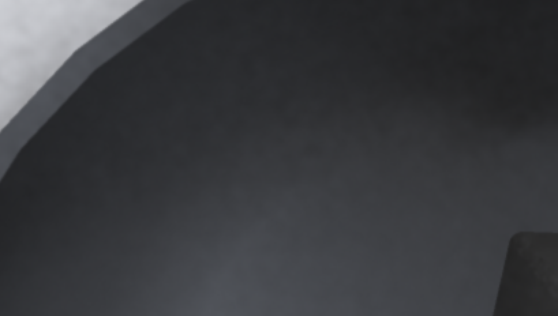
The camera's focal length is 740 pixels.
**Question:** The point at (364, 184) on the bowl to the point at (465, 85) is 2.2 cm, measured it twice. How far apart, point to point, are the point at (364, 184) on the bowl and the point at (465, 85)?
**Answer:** 2.2 cm

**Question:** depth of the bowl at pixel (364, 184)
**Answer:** 12.1 cm

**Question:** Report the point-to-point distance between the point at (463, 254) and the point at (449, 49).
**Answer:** 3.7 cm

